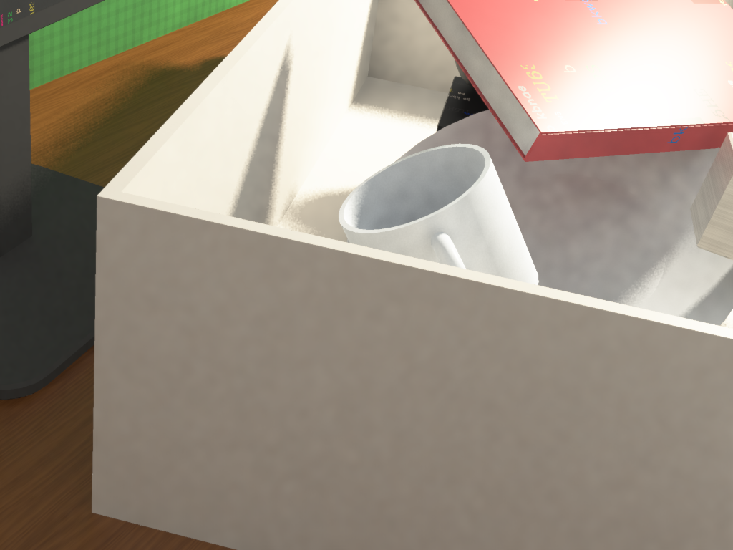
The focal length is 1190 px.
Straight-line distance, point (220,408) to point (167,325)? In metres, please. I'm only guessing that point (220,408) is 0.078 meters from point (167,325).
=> 0.045 meters
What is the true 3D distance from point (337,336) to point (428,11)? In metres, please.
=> 0.31 meters
